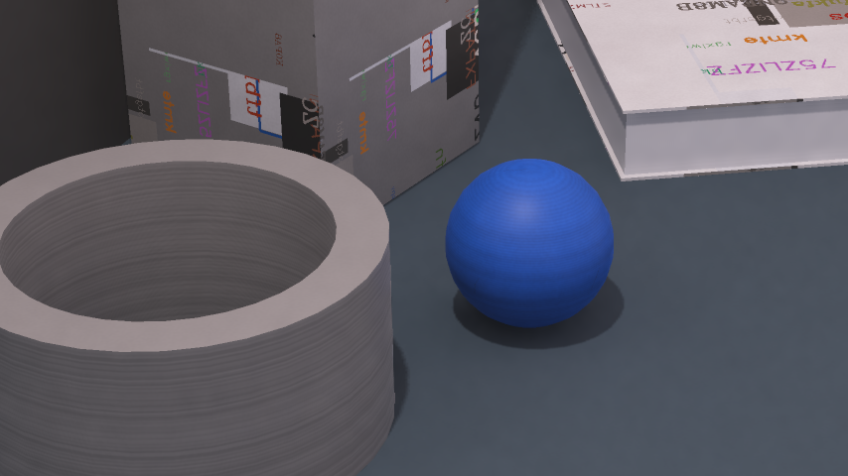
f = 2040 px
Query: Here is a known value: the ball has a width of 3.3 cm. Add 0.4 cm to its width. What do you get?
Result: 3.7 cm.
